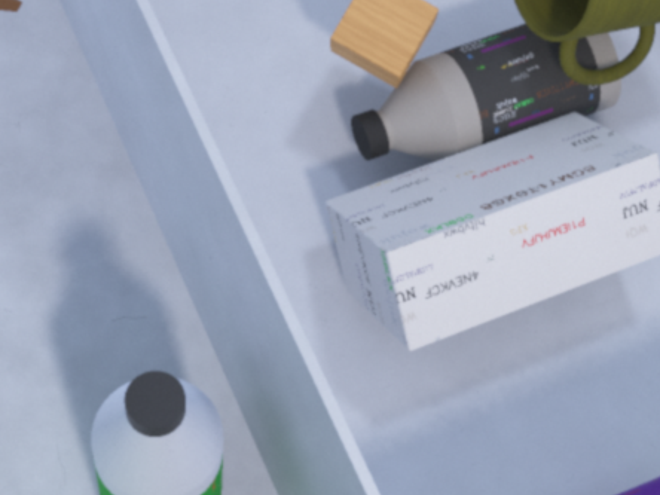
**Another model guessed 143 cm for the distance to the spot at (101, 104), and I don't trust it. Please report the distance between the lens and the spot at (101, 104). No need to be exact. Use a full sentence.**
The depth of the spot at (101, 104) is 108 cm.

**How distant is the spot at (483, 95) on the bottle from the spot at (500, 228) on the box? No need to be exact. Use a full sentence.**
The Euclidean distance from the spot at (500, 228) on the box to the spot at (483, 95) on the bottle measures 12 cm.

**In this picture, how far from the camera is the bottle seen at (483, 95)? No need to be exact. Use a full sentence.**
The distance from the camera to the bottle seen at (483, 95) is 103 cm.

